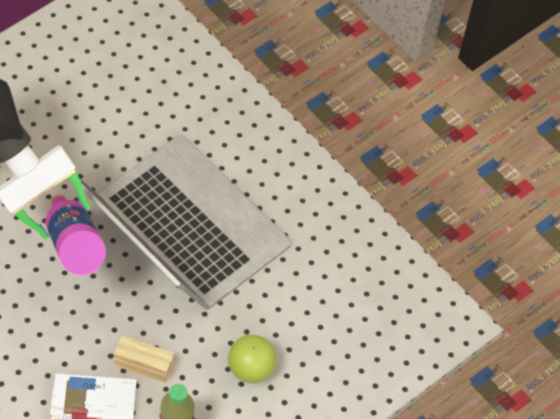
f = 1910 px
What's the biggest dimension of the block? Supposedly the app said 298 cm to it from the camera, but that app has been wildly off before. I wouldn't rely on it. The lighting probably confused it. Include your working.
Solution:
Distance from the camera ≈ 329.6 cm
Edges: (115, 349), (171, 368)
Span in the image = √((171 − 115)² + (368 − 349)²) = 59 px
True span = distance from the camera × span in the image / focal length = 329.6 × 59 / 1910 = 10.2 cm
